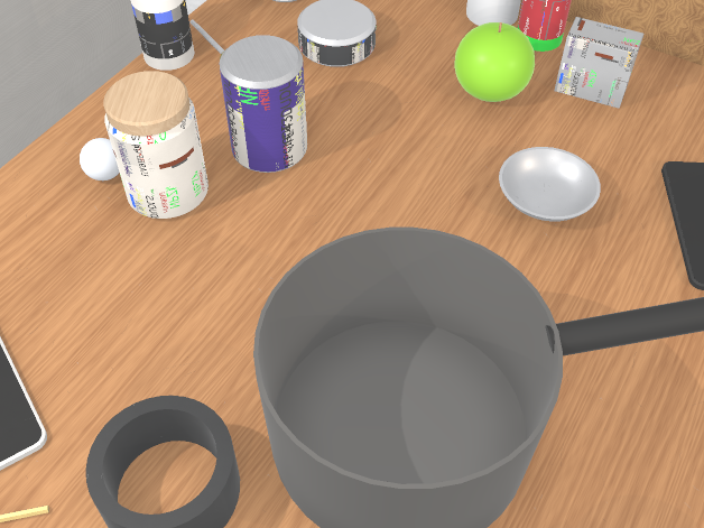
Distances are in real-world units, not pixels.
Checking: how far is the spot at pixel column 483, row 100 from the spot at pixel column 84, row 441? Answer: 502 mm.
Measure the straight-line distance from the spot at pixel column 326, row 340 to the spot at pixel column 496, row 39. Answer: 351 mm.
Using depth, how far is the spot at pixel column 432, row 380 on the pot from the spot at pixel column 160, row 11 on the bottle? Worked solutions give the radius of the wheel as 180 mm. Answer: 468 mm.
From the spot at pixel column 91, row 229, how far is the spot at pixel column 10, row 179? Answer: 108 mm.
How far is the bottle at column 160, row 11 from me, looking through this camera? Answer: 846 mm.
